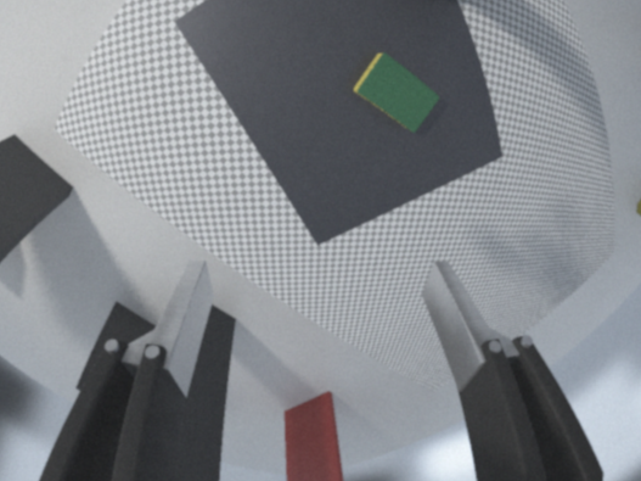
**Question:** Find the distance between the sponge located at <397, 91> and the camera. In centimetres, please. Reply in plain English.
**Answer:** The sponge located at <397, 91> has a depth from the camera of 33.1 cm.

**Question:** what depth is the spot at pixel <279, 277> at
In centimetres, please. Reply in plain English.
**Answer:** The camera sees the spot at pixel <279, 277> at a depth of 50.5 cm.

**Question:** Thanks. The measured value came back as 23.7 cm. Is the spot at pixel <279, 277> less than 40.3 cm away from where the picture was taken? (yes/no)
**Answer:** yes

